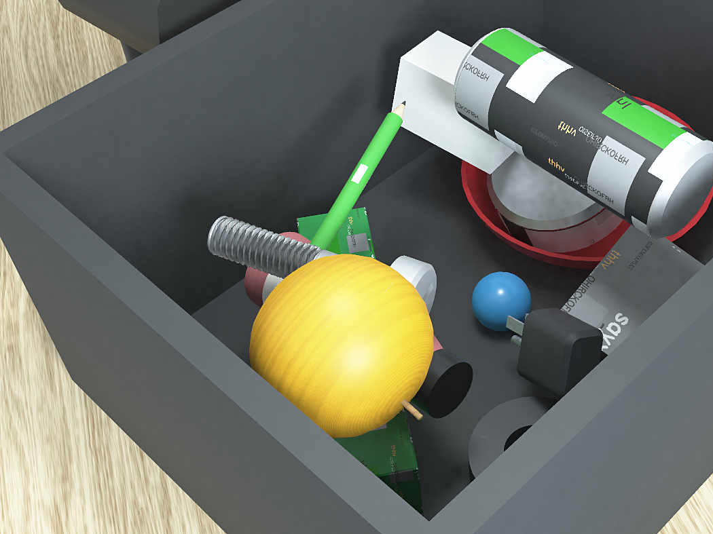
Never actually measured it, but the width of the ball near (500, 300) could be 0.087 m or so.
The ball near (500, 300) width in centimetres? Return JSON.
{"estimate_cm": 3.3}
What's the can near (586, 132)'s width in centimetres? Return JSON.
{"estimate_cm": 5.1}
